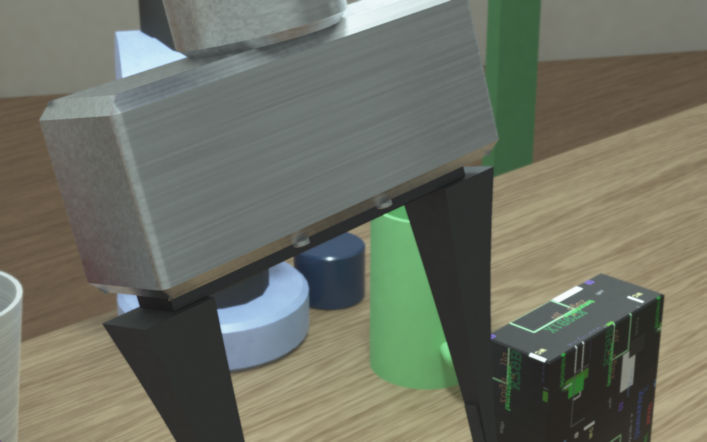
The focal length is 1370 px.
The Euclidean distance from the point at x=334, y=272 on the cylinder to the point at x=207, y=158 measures 61 centimetres.
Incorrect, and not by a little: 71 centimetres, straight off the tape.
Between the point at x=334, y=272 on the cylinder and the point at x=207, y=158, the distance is 71 centimetres.
